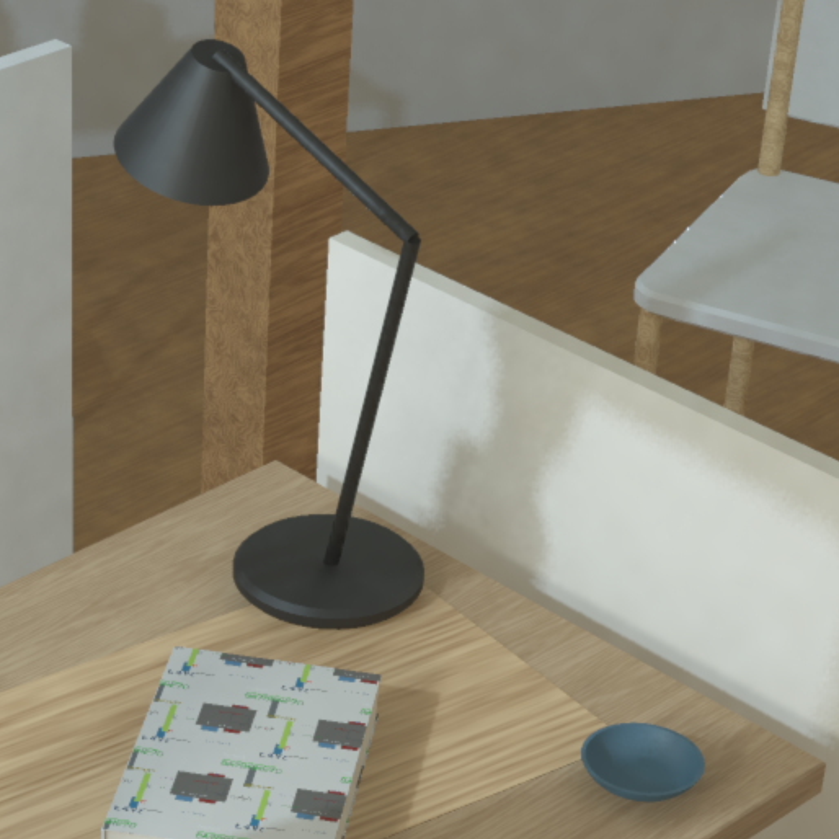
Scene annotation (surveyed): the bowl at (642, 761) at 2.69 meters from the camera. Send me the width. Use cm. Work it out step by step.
Distance from the camera ≈ 269.0 cm (your figure)
Edges: (583, 762), (704, 762)
Span in pixels = 704 − 583 = 121 px
Focal length ≈ 2860 px
True span = distance from the camera × span in pixels / focal length = 269.0 × 121 / 2860 = 11.4 cm
